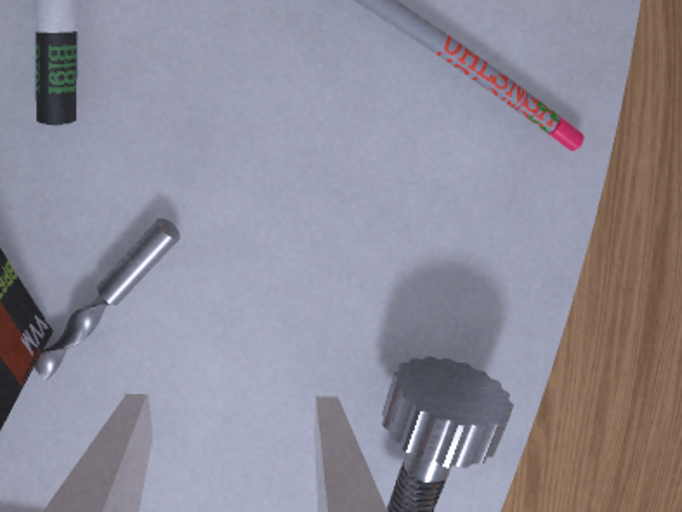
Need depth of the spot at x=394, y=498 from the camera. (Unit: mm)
279 millimeters
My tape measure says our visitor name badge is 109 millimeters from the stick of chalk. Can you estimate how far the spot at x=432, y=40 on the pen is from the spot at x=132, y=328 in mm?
156 millimeters
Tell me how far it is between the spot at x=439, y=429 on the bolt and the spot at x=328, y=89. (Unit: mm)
125 millimeters
